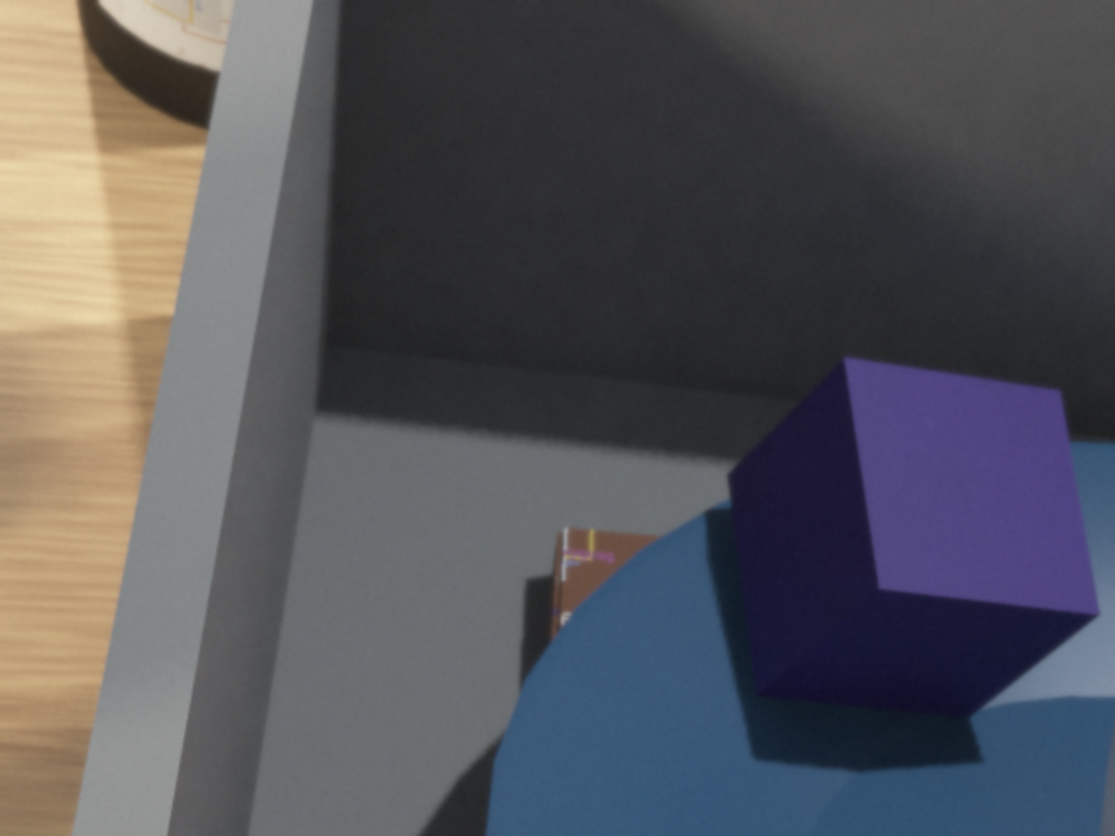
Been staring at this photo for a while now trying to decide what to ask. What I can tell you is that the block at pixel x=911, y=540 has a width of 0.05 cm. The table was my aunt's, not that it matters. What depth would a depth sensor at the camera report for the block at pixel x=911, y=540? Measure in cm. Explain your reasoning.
0.05 cm can't be right, so I'll go by the picture.
Actual span: about 5.0 cm
Edge pixels: (738, 559), (1081, 514)
Apparent span = sqrt((1081 - 738)^2 + (559 - 514)^2) = 346 px
Focal length: about 3520 px
Depth = focal length * actual span / apparent span = 3520 * 5.0 / 346 = 50.9 cm
